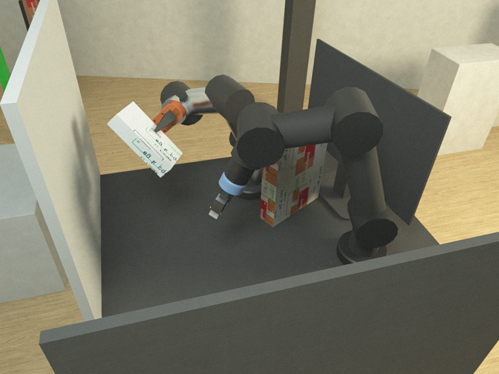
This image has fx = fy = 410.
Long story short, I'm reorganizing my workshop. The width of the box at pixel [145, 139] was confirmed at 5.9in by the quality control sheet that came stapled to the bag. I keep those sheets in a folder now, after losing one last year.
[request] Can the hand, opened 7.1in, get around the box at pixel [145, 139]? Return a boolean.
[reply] True
